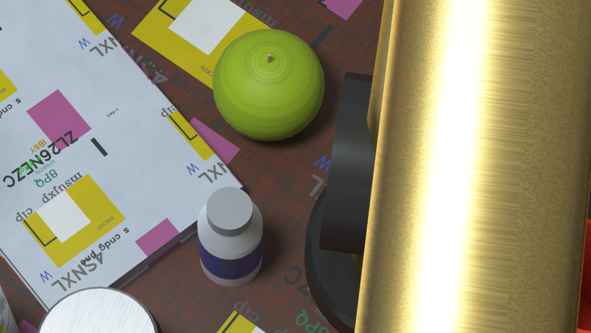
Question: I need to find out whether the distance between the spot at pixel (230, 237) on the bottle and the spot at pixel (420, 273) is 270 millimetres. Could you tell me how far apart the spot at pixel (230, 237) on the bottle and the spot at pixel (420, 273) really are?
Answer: Around 497 millimetres

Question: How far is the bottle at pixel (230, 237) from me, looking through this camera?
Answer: Around 1116 millimetres

